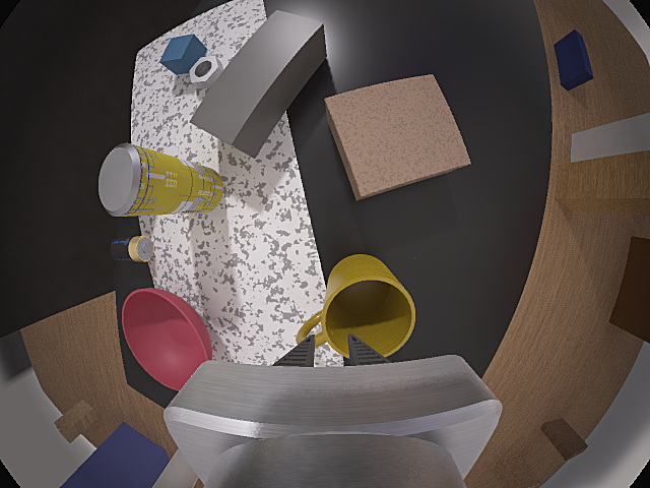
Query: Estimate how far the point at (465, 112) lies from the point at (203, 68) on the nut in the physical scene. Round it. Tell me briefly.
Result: Around 33 centimeters.
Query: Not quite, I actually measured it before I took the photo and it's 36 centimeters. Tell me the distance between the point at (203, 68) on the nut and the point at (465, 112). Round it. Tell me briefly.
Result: 36 centimeters
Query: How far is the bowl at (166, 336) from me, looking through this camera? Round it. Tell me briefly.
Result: The camera is 30 centimeters from the bowl at (166, 336).
